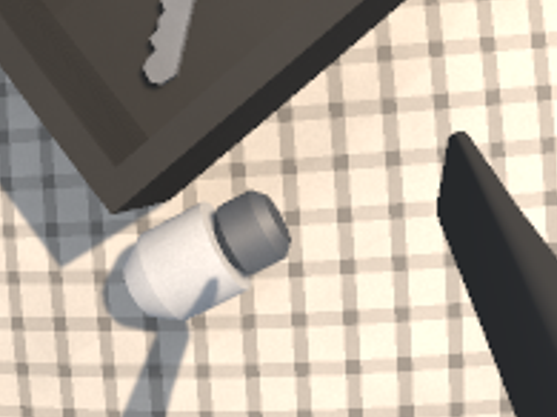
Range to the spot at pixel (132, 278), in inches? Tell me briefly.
Maybe 7 inches.
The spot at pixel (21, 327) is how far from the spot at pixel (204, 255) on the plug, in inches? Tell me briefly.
Straight line: 3 inches.
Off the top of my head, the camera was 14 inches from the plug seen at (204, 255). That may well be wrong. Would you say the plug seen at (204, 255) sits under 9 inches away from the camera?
Yes.
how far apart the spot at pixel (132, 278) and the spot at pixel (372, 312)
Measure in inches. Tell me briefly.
Looks like 2 inches.
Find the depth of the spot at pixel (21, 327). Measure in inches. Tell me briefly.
9 inches or so.
